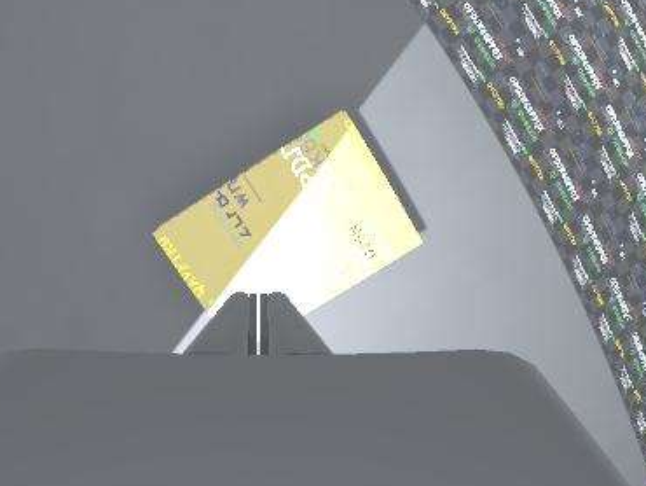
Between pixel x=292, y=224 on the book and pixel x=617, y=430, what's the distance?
Around 441 millimeters.

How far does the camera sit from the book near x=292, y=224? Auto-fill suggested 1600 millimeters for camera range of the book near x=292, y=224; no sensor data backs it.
Its depth is about 455 millimeters.

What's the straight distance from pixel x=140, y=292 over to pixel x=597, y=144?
~1026 millimeters

